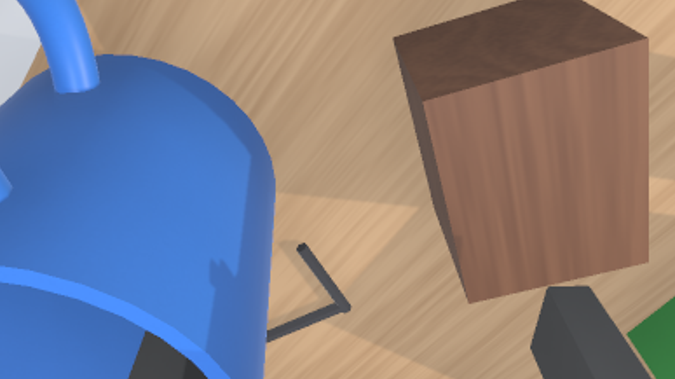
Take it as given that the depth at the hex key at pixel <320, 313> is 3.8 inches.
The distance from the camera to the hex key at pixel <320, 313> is 3.8 inches.
